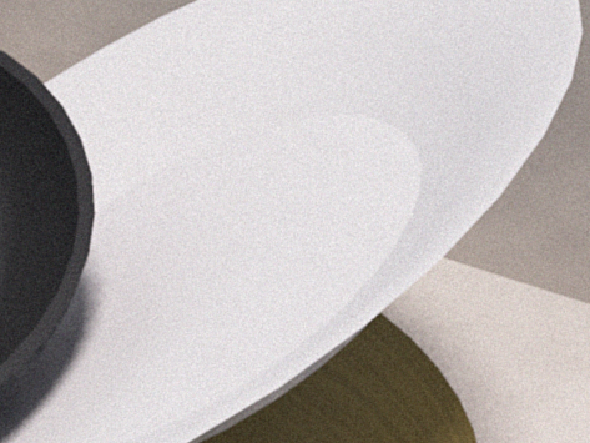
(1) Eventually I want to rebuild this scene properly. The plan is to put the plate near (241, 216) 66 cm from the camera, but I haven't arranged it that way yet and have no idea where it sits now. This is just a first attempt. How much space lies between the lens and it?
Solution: approx. 37.7 cm
